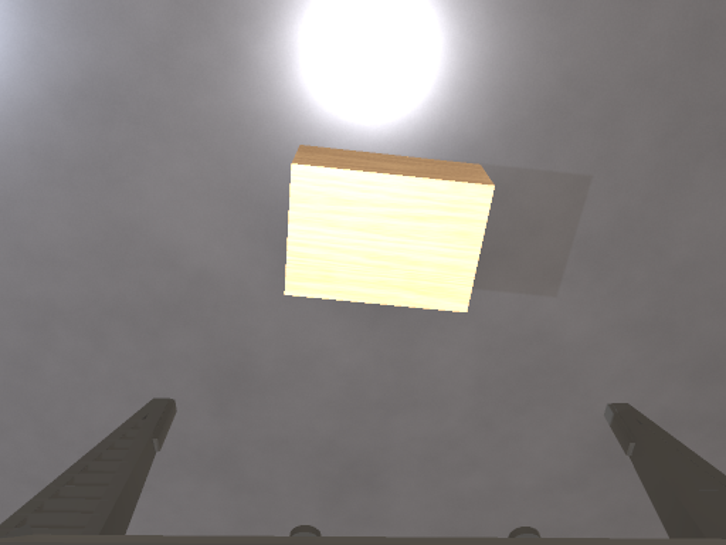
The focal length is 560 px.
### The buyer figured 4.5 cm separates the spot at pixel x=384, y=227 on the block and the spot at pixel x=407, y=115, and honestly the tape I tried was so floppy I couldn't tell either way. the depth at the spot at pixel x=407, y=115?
approximately 24.3 cm

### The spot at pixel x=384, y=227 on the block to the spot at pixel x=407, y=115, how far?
approximately 5.2 cm

